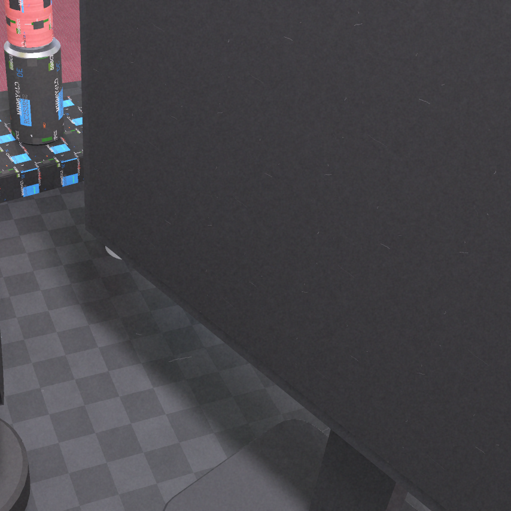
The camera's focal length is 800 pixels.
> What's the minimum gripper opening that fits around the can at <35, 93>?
0.064m, roughly.
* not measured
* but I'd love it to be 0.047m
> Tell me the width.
It's about 0.064m across.
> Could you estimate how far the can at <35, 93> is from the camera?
That's 0.944m.
